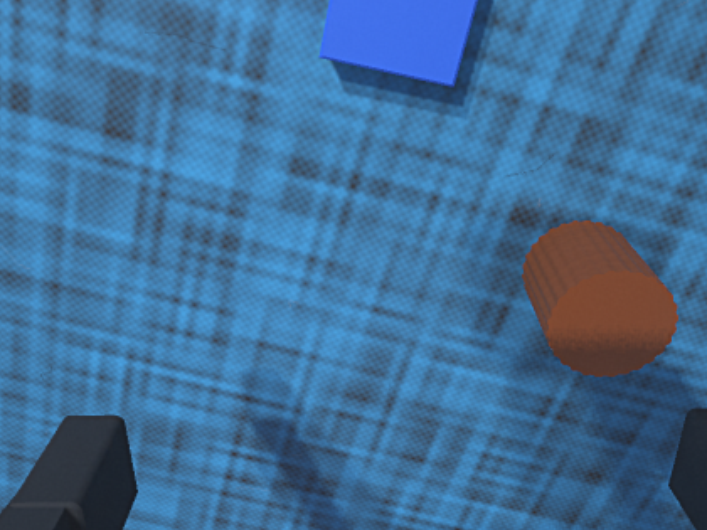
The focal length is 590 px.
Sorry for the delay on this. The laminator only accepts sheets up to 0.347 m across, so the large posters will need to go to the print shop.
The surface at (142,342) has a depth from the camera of 0.169 m.
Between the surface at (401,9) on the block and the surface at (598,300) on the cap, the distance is 0.073 m.
